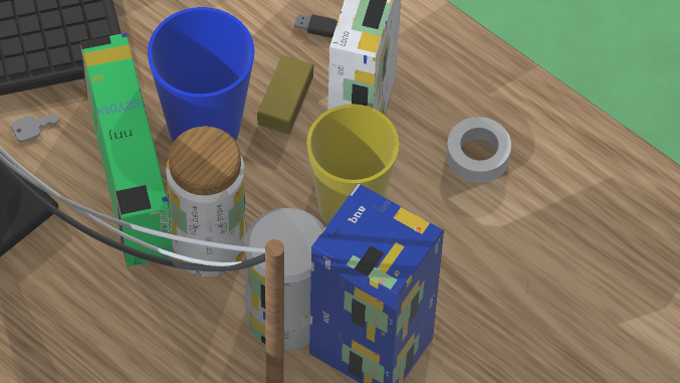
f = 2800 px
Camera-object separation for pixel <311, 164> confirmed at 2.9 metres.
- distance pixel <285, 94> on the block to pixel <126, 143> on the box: 0.2 metres
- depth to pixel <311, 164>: 2.9 metres
